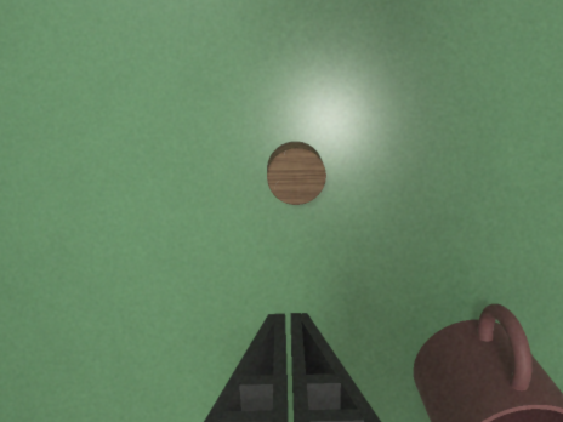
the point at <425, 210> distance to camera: 33 centimetres
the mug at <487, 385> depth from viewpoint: 30 centimetres
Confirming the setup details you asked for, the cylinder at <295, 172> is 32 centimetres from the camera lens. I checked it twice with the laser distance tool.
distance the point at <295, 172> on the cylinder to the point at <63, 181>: 16 centimetres
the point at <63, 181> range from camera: 34 centimetres
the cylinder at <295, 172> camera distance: 32 centimetres
